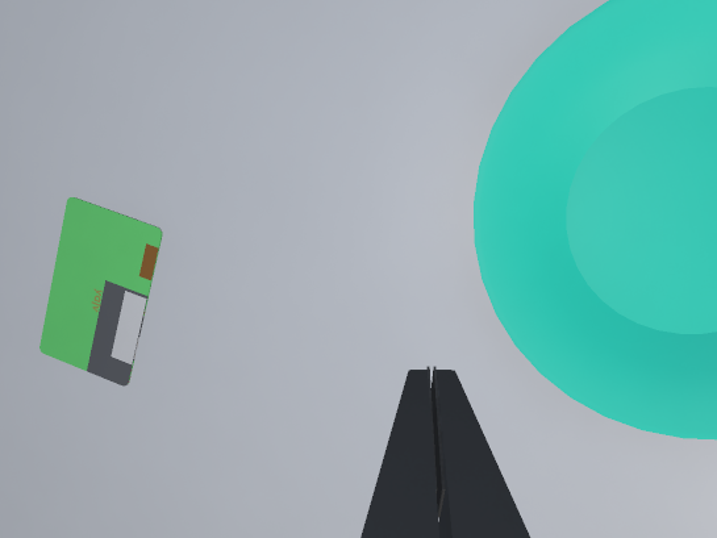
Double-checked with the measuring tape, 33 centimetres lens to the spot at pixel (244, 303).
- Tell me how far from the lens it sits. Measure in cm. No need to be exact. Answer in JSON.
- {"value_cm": 33}
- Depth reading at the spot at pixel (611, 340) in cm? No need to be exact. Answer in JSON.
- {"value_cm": 26}
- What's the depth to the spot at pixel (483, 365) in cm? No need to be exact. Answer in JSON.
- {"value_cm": 29}
